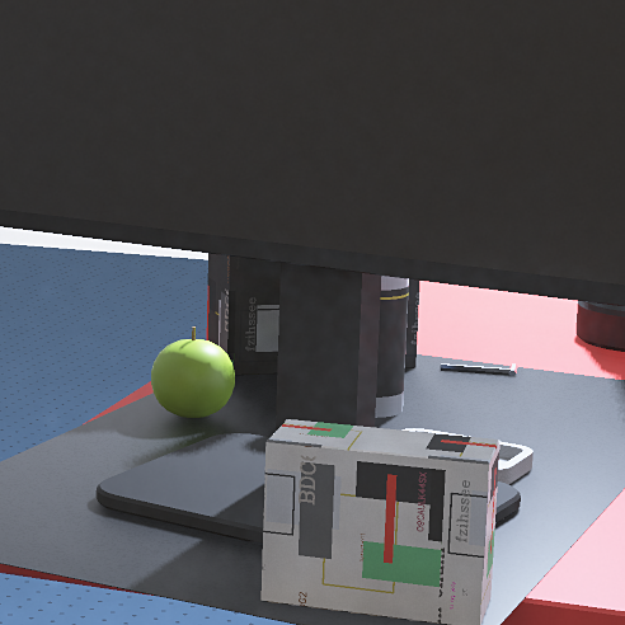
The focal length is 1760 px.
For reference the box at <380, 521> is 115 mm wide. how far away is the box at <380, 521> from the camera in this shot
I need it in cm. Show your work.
Real span ≈ 11.5 cm (given)
Edge pixels: (264, 512), (493, 534)
Span in the image = √((493 − 264)² + (534 − 512)²) = 230 px
Depth = focal length × real span / span in the image = 1760 × 11.5 / 230 = 88.0 cm
